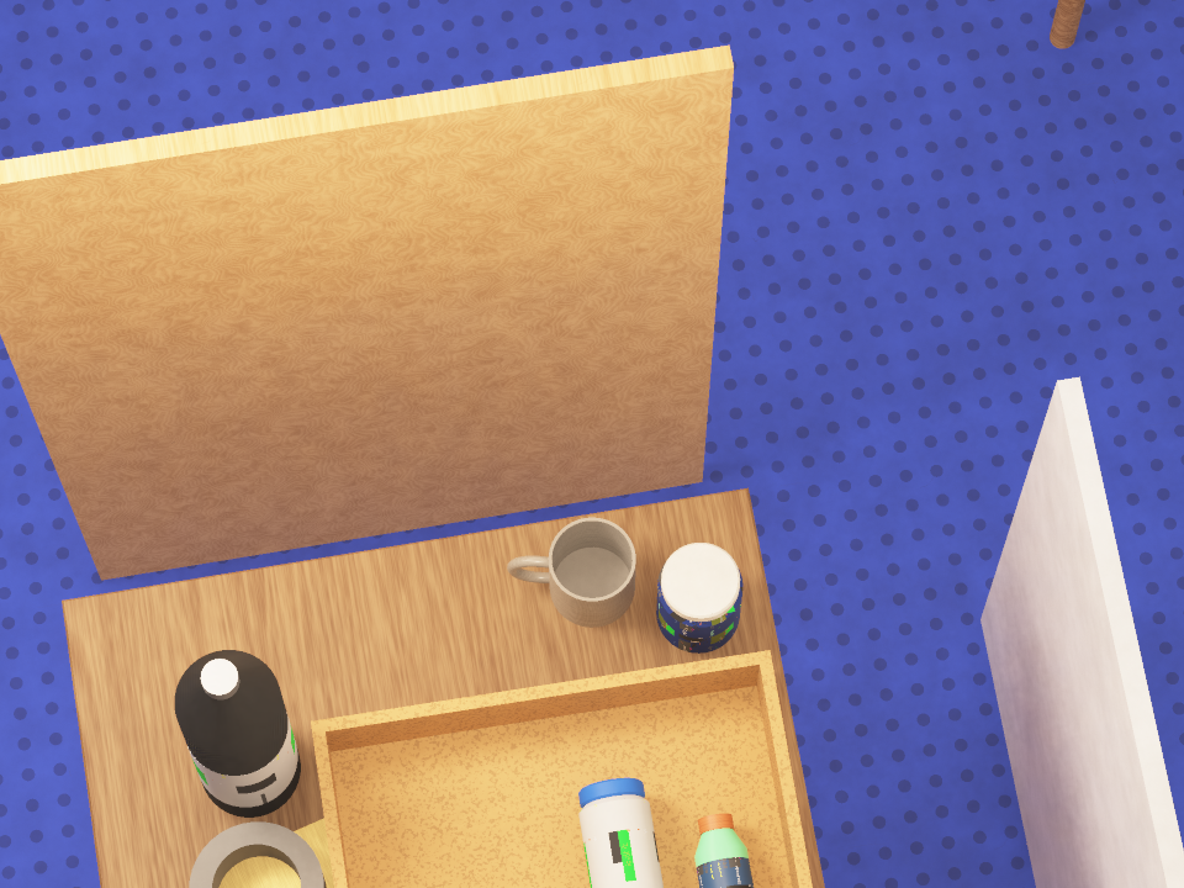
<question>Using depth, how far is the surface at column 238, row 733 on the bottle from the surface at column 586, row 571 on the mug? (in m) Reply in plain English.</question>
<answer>Estimated: 0.43 m.</answer>
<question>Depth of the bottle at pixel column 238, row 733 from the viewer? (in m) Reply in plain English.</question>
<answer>It's roughly 3.38 m from the lens.</answer>
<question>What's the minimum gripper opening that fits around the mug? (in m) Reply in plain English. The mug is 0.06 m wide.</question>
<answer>0.06 m wide.</answer>
